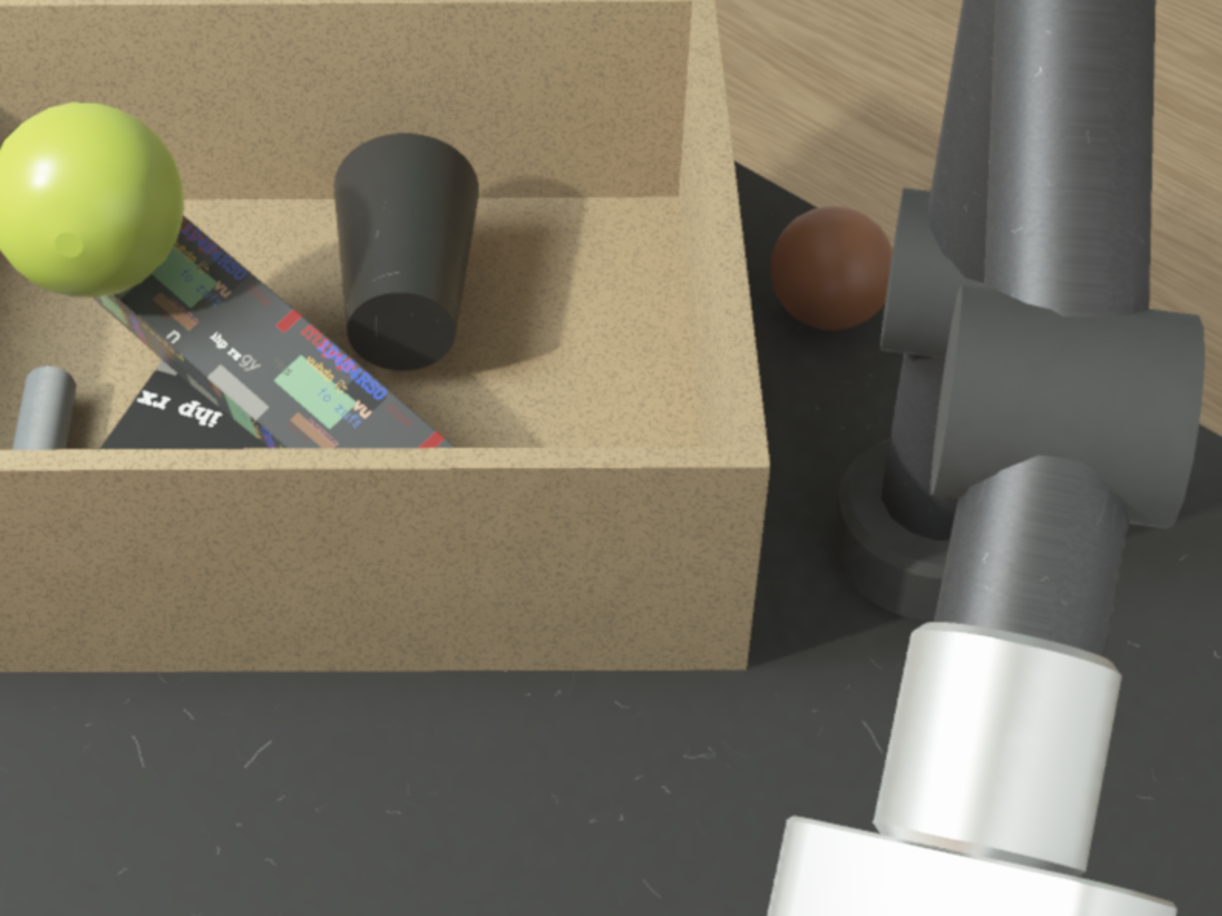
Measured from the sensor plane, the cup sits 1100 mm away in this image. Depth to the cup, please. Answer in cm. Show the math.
Distance from the camera ≈ 110.0 cm (as stated)
Answer: 110.0 cm
